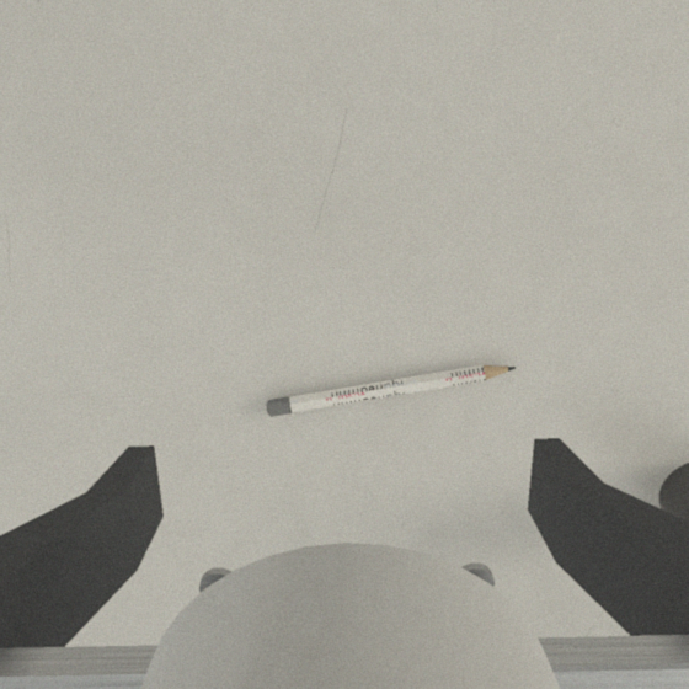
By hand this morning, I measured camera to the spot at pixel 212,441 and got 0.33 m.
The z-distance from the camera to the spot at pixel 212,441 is 0.33 m.
